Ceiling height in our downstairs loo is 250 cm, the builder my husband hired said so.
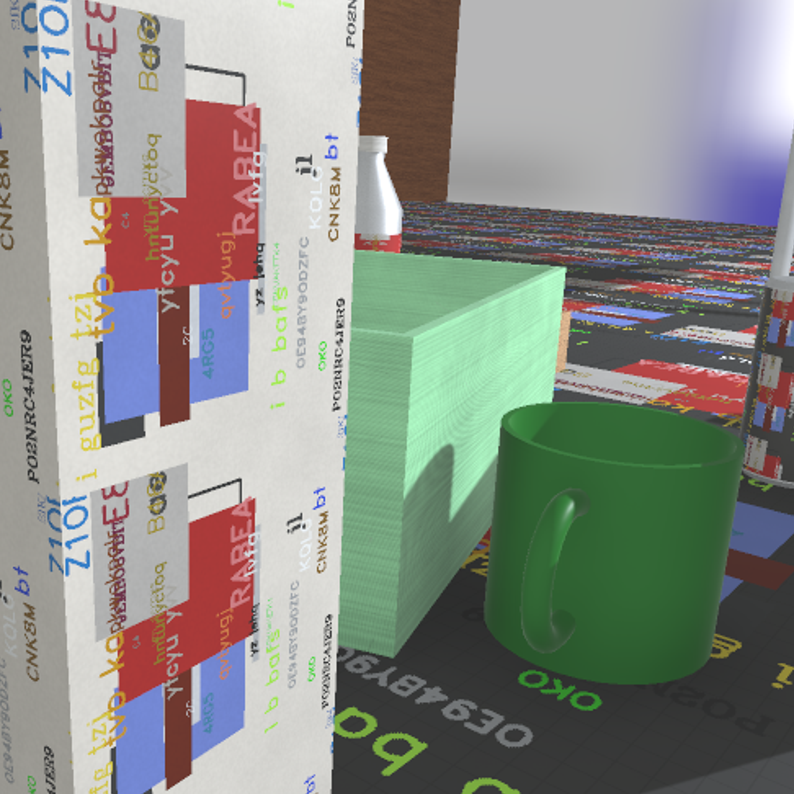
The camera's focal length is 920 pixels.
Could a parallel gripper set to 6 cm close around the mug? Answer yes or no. no
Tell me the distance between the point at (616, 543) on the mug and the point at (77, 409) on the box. Measured point to point, the point at (616, 543) on the mug and the point at (77, 409) on the box are 22.2 cm apart.
